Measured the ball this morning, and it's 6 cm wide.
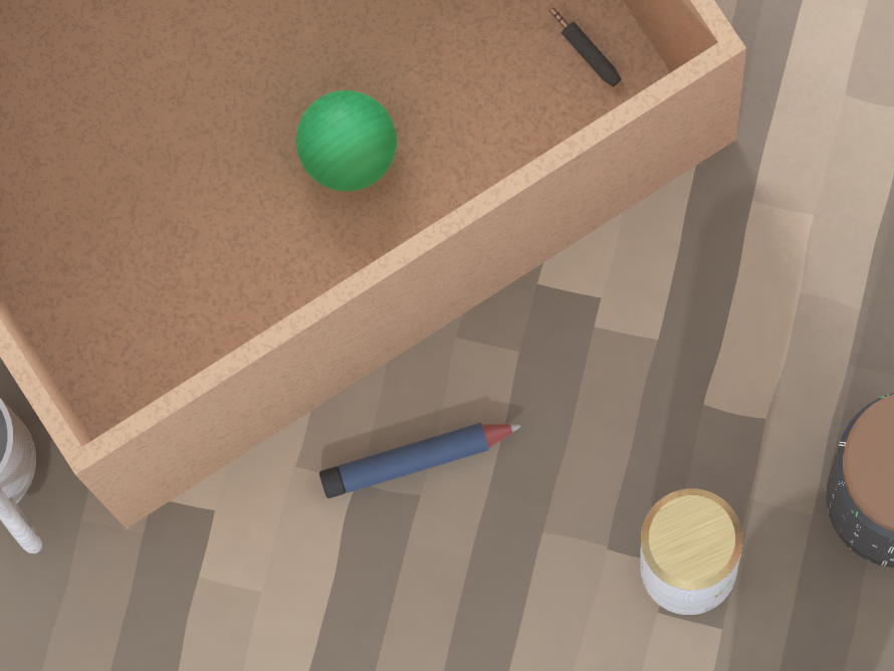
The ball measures 6 cm across.
